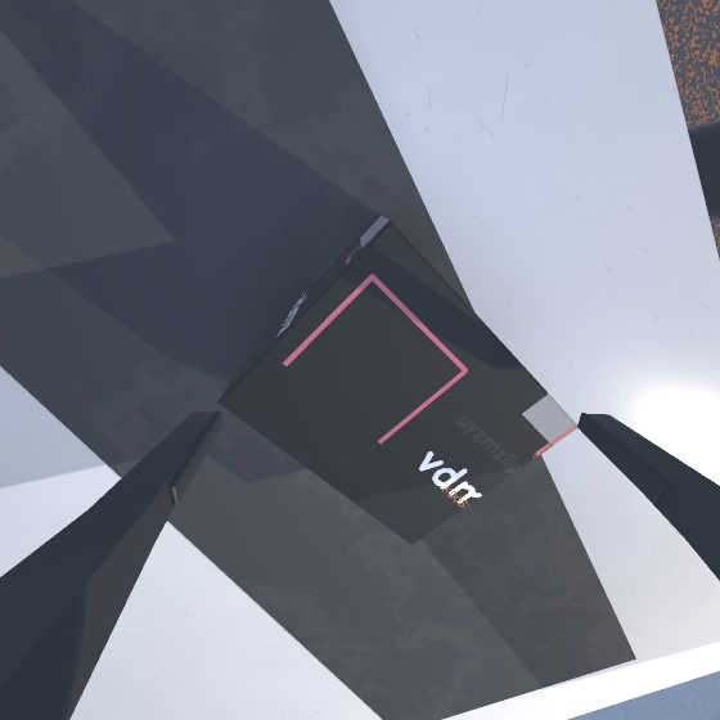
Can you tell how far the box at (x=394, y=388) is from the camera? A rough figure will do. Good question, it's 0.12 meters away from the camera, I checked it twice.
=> 0.12 meters.
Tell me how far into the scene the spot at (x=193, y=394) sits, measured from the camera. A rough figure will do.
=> It's 0.19 meters away.
